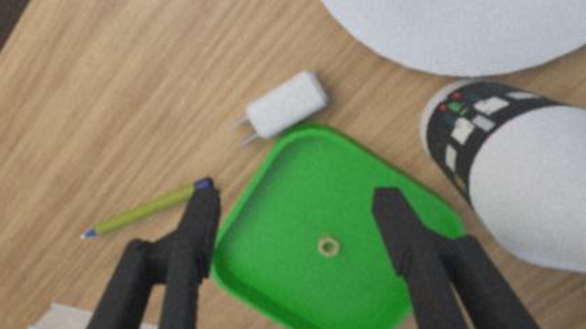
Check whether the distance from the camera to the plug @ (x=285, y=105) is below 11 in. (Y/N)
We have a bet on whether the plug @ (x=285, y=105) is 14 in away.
Y
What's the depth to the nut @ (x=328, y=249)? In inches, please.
Around 10.6 in
